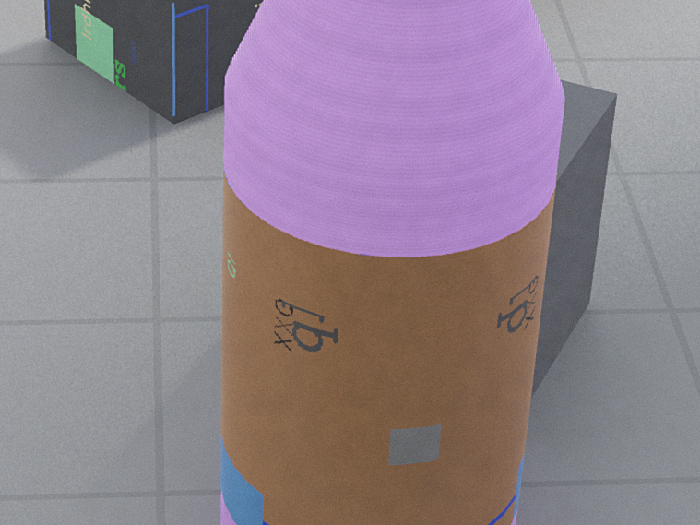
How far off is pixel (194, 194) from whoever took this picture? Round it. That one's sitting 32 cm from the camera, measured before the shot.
32 cm.
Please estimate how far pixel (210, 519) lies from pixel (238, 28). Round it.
10 cm.
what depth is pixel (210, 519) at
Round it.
26 cm.
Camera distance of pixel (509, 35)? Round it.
21 cm.
